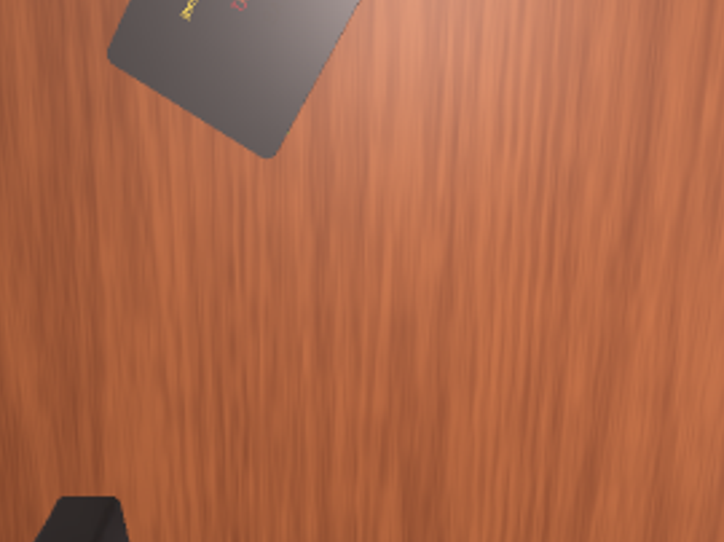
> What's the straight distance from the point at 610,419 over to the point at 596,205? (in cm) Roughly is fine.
My estimate is 6 cm.
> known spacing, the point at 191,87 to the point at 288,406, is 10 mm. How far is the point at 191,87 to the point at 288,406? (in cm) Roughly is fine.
That 10 mm doesn't fit this picture. I'd estimate 10 cm.
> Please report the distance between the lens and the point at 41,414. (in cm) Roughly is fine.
Roughly 31 cm.
